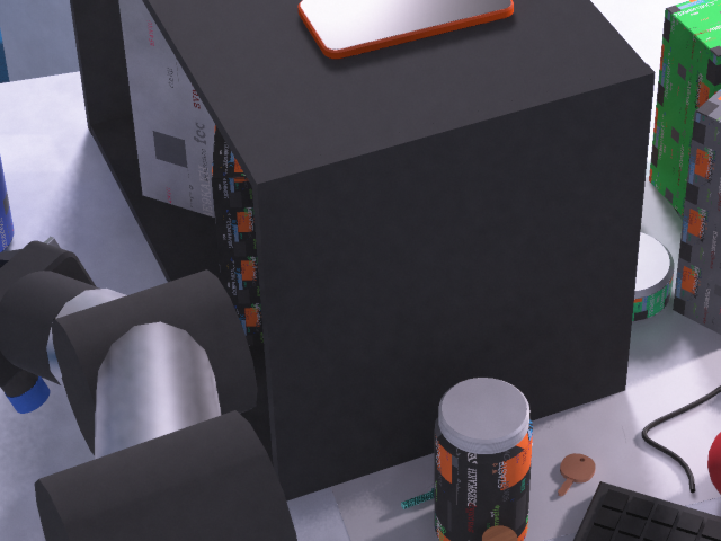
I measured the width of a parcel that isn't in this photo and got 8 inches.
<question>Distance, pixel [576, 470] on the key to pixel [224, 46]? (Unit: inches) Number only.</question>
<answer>16.5</answer>
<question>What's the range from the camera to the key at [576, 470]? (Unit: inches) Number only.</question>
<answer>61</answer>
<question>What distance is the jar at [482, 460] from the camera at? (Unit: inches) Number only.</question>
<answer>55.6</answer>
